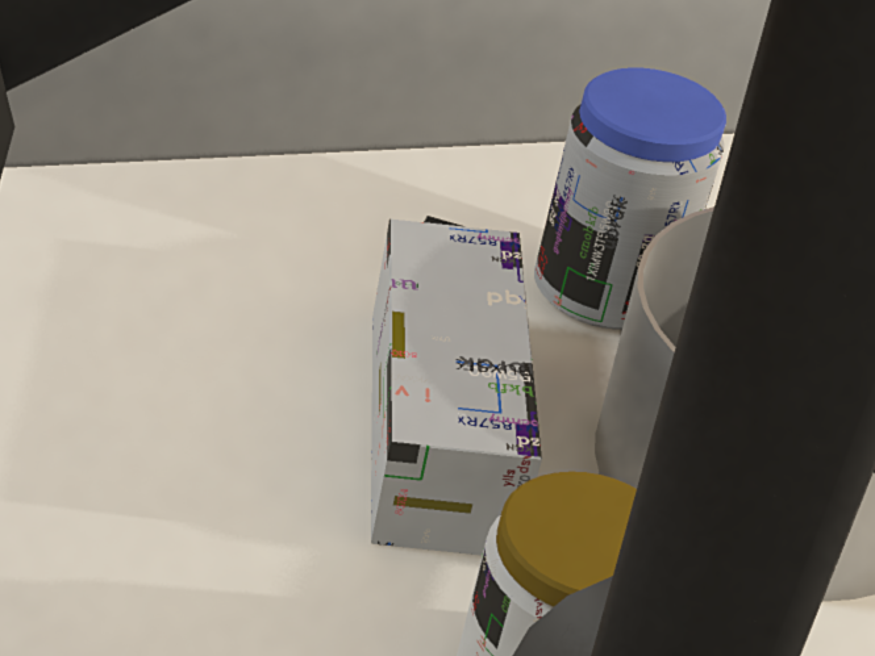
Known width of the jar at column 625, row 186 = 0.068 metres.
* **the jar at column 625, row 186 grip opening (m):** 0.068
